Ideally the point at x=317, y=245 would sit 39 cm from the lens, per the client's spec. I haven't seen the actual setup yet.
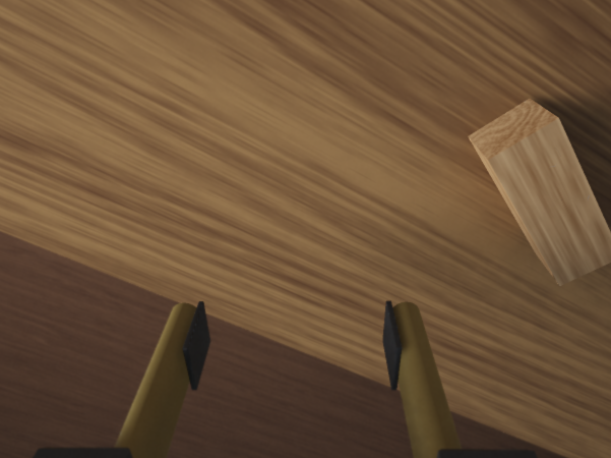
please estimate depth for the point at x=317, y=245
19.4 cm
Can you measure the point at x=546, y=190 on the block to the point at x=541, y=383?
14 cm
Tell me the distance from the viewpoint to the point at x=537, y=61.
15.2 cm
